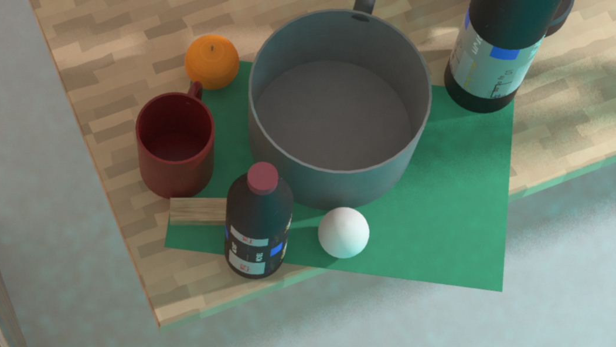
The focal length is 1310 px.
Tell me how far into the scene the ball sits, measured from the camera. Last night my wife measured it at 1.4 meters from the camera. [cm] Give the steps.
Distance ≈ 140.0 cm (as stated)
No estimate is needed, so the answer is 140.0 cm.
